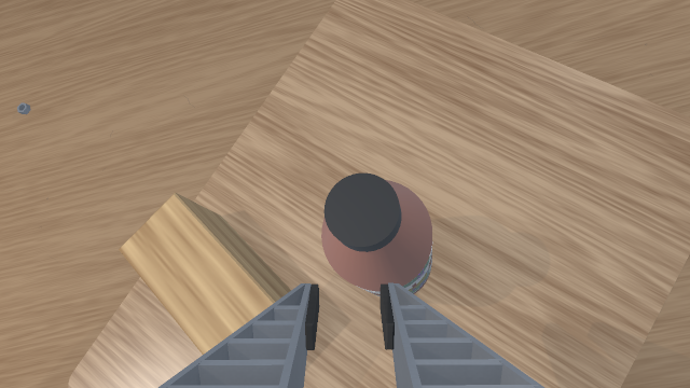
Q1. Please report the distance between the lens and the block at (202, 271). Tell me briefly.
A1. Close to 275 millimeters.

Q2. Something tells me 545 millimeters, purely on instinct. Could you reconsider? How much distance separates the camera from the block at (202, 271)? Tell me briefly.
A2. I'd say 275 millimeters.

